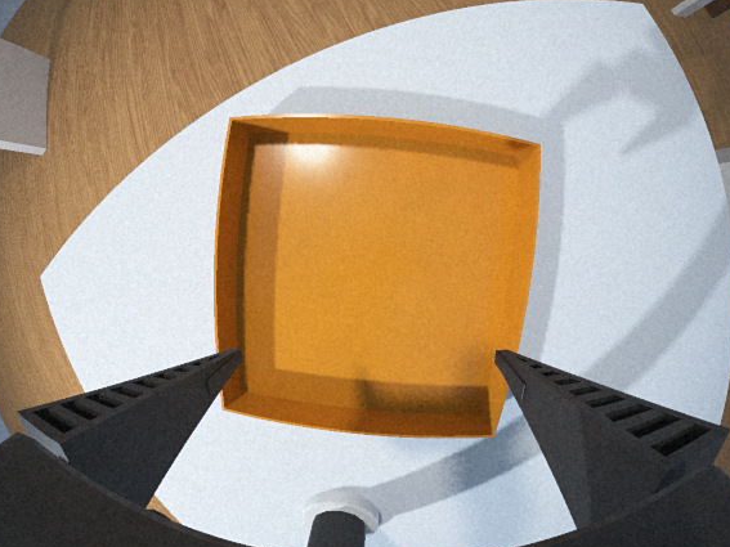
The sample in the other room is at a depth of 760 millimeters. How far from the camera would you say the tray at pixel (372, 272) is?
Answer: 243 millimeters or so.
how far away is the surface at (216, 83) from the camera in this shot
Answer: 810 millimeters.
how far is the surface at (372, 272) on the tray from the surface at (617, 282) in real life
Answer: About 252 millimeters apart.
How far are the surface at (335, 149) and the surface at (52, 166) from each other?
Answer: Straight line: 1758 millimeters.
